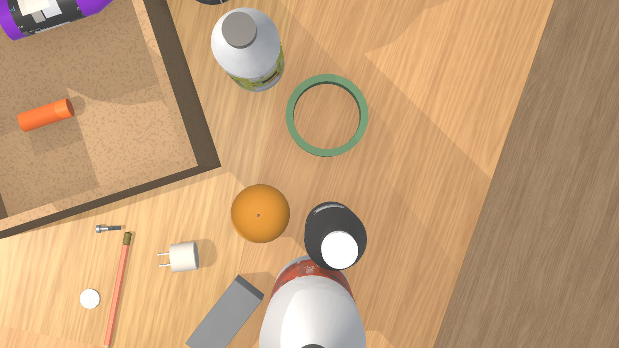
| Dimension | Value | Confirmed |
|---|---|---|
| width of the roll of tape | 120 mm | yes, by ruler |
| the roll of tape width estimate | 120 mm |
